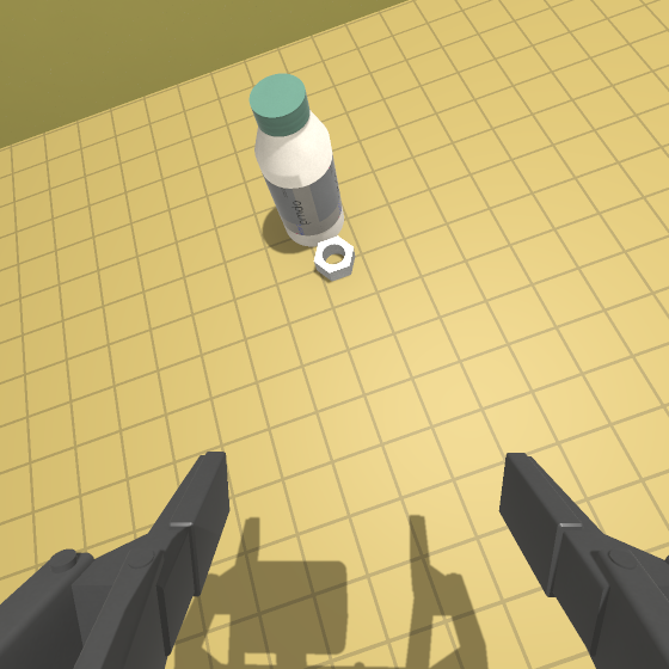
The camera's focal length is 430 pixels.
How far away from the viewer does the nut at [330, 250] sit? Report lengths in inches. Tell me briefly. Maybe 12.3 inches.
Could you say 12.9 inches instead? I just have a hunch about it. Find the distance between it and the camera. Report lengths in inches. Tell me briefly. I'd say 12.3 inches.
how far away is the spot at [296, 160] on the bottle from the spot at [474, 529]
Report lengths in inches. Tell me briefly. The distance is about 9.1 inches.
